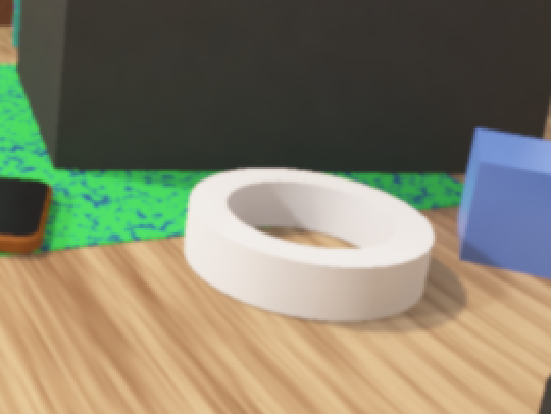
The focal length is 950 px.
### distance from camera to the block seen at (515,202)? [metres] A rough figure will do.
0.46

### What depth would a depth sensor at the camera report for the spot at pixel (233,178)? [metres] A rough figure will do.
0.46

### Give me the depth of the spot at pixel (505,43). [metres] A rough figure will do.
0.57

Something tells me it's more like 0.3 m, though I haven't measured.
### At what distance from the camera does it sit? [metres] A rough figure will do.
0.57

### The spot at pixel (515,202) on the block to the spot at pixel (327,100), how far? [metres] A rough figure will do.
0.13

